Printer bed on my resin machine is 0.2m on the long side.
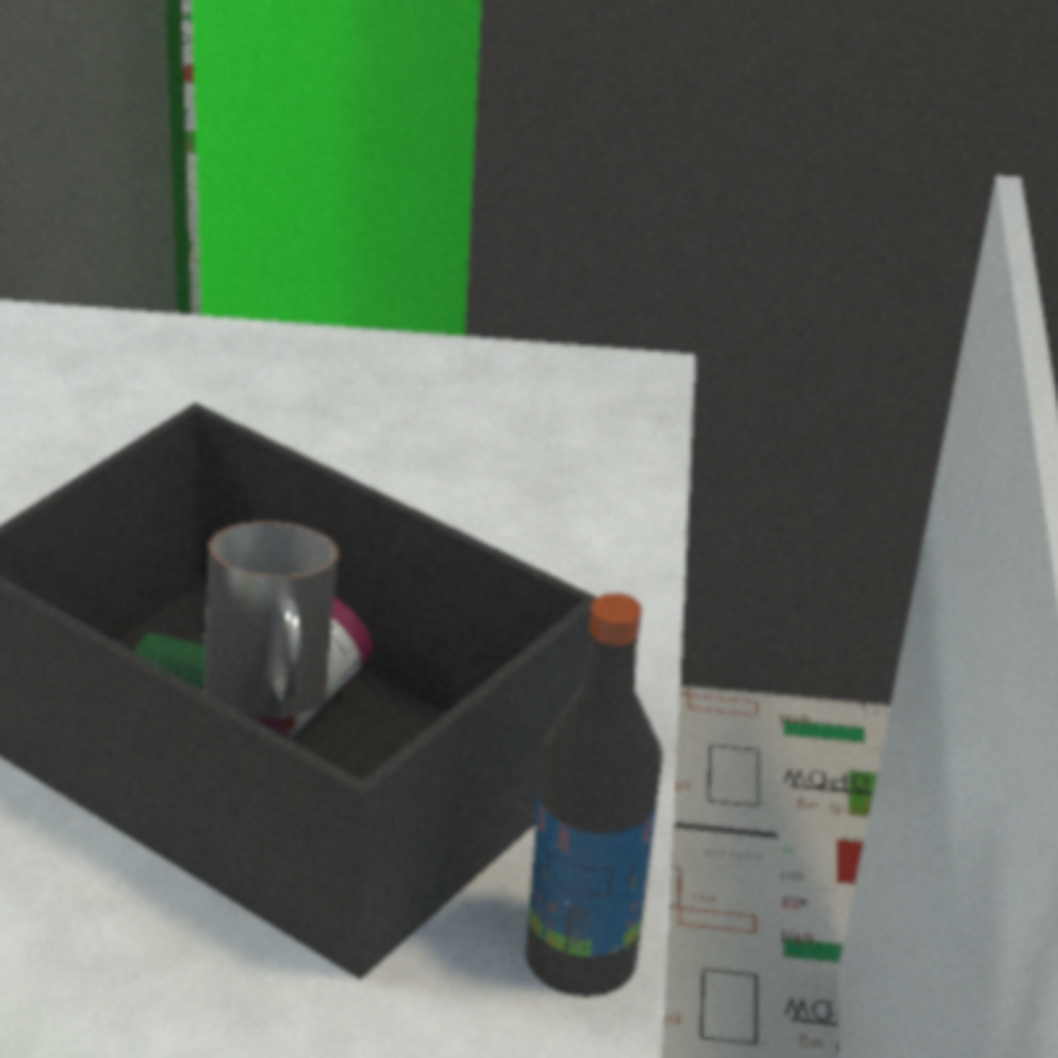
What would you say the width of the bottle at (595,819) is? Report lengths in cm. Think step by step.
Depth ≈ 153.8 cm
Edges: (540, 787), (656, 801)
Size in pixels = √((656 − 540)² + (801 − 787)²) = 117 px
Focal length ≈ 2450 px
Actual size = depth × size in pixels / focal length = 153.8 × 117 / 2450 = 7.3 cm
